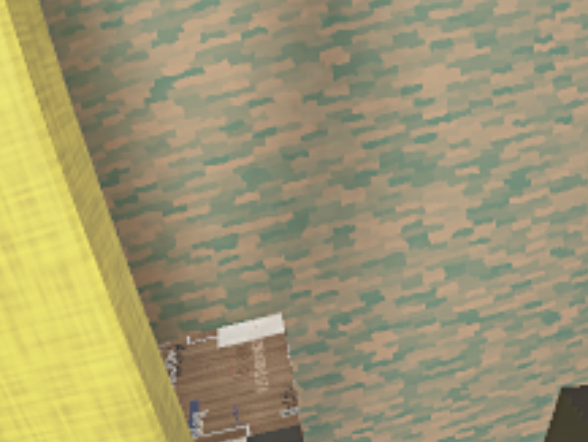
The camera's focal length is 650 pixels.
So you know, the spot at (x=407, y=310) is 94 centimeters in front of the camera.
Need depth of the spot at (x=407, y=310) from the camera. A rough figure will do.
It's 94 centimeters away.

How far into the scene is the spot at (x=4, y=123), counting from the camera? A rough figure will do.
The depth is 13 centimeters.

